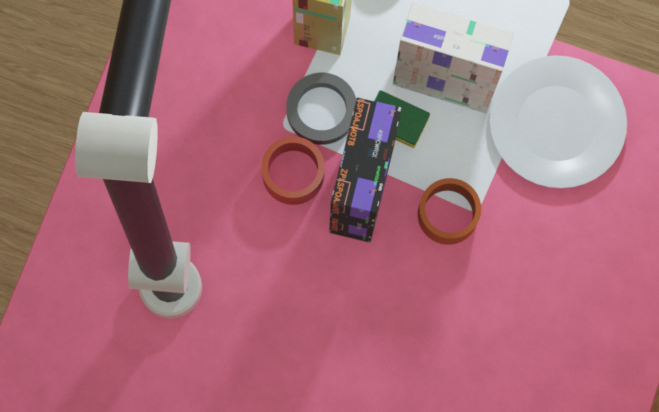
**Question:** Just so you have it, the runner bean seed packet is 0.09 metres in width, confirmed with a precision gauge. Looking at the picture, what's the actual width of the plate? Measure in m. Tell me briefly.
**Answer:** 0.21 metres

